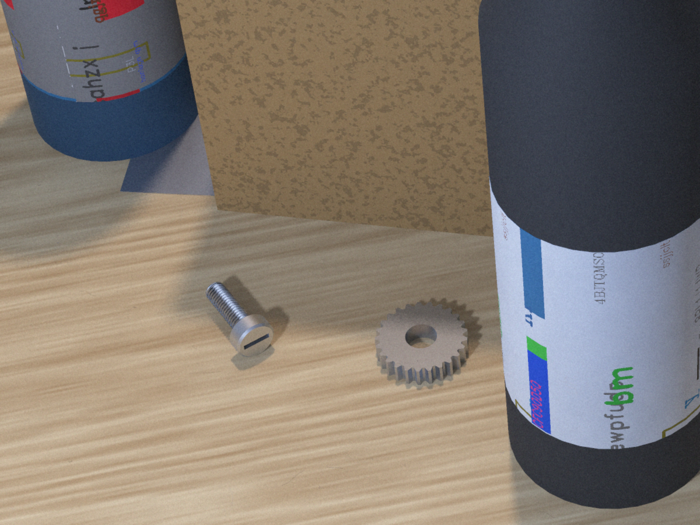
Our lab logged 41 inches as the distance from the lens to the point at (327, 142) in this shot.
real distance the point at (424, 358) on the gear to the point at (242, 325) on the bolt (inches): 3.3
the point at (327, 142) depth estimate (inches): 41
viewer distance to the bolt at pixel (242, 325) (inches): 39.9
